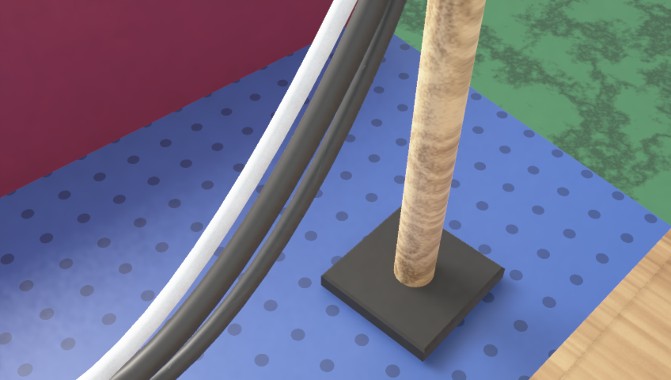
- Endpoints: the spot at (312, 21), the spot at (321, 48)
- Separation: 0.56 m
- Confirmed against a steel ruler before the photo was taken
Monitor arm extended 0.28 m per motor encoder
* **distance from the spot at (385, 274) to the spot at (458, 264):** 0.069 m
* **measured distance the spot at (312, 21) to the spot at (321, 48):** 0.56 m
